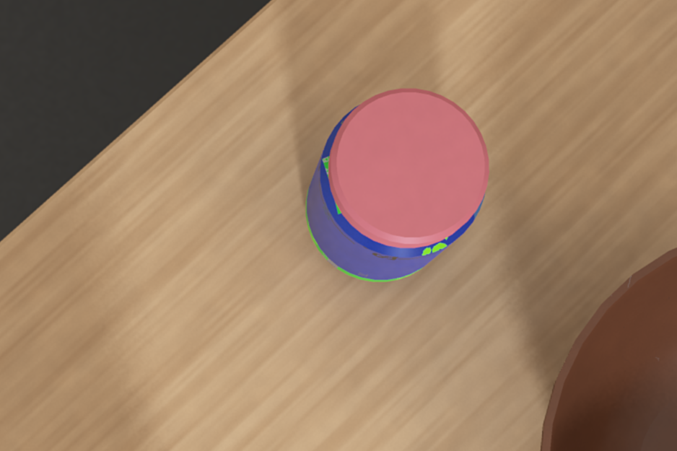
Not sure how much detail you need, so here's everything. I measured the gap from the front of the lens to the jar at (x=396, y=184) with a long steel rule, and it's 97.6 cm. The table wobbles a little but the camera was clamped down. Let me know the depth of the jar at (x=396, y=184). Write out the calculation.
Distance = 97.6 cm (from the question)
So the depth is 97.6 cm.
